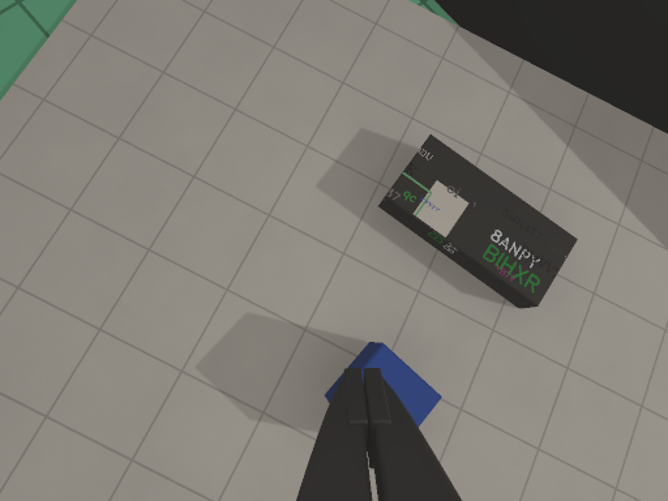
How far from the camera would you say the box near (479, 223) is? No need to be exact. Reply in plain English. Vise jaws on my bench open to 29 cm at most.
In camera coordinates, the box near (479, 223) has a depth of 25 cm.
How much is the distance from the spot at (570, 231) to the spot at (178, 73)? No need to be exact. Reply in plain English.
The Euclidean distance from the spot at (570, 231) to the spot at (178, 73) measures 26 cm.
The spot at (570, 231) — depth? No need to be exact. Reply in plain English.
Seen from the camera, the spot at (570, 231) lies at a depth of 28 cm.
